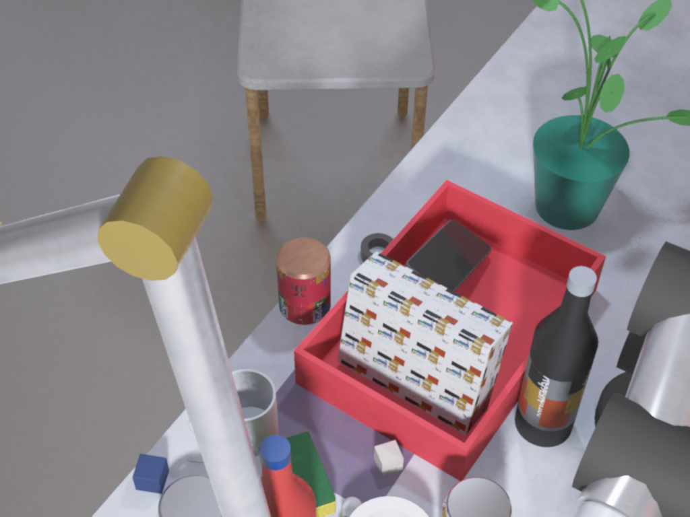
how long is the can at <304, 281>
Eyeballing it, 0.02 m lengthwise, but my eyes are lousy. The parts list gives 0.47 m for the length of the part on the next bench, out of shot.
about 0.12 m
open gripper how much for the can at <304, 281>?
about 0.07 m
